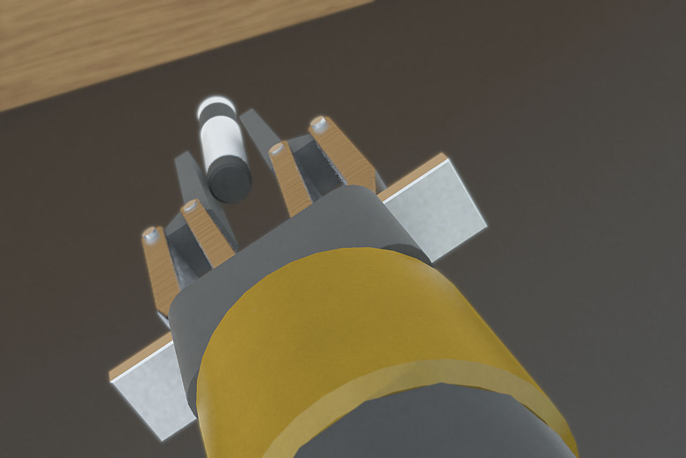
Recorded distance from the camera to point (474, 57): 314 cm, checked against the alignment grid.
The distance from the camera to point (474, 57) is 314 cm.
